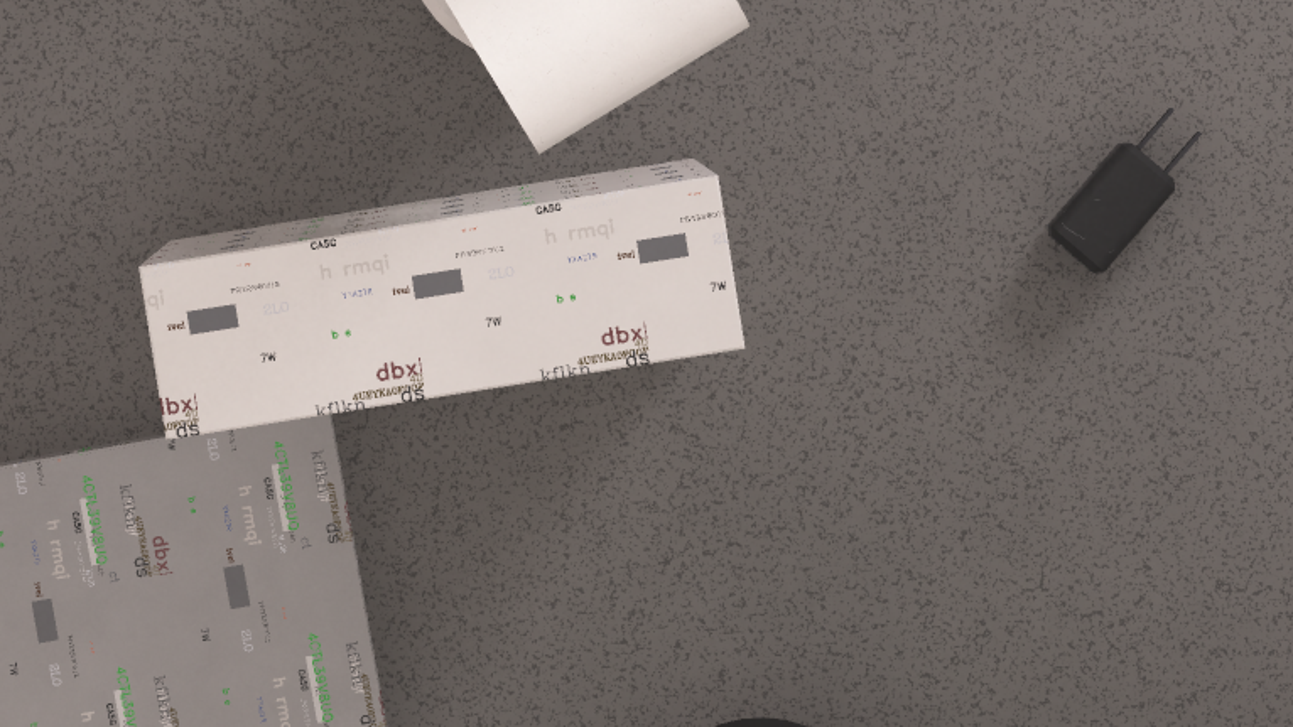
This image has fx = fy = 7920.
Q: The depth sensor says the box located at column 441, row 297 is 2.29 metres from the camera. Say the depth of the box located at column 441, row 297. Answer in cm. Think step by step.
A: Depth ≈ 229.0 cm, as given
There's nothing to calculate: the depth is 229.0 cm.
